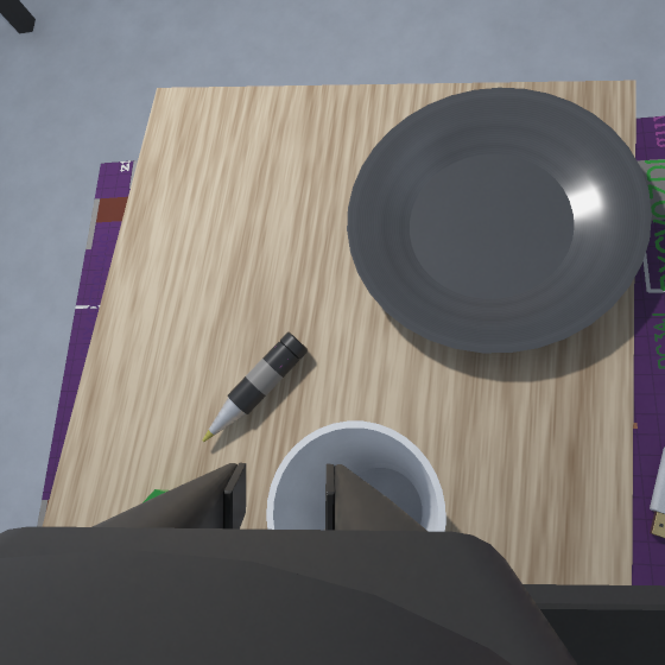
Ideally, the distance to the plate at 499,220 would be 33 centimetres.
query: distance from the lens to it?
37.1 centimetres
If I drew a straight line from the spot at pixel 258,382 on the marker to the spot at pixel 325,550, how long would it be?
29.7 centimetres
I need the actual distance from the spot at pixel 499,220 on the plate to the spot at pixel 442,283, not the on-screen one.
5.6 centimetres
